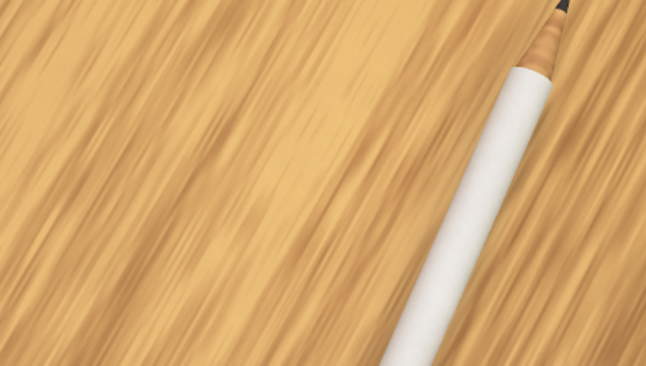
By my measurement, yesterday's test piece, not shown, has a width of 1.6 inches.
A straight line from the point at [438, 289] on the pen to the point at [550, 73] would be 1.8 inches long.
